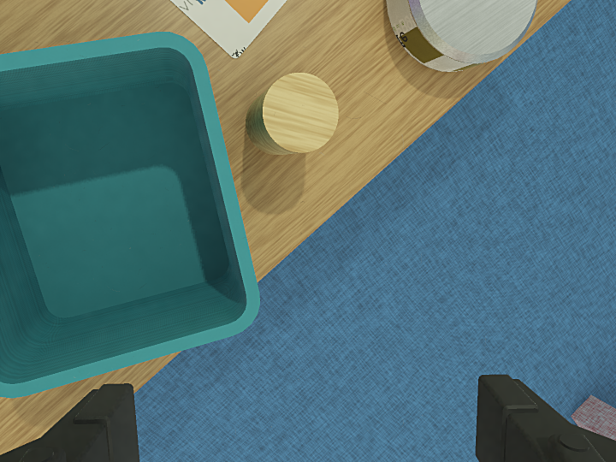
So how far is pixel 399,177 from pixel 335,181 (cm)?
Somewhere around 75.5 centimeters.

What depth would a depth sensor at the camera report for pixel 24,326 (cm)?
About 22.4 centimeters.

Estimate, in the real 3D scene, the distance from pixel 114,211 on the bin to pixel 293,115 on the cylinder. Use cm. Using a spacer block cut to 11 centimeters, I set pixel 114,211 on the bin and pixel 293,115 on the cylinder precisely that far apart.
The stated value is 11 centimeters.

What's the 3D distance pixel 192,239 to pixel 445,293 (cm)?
Straight line: 86.5 centimeters.

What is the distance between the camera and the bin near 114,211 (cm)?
That's 24.7 centimeters.

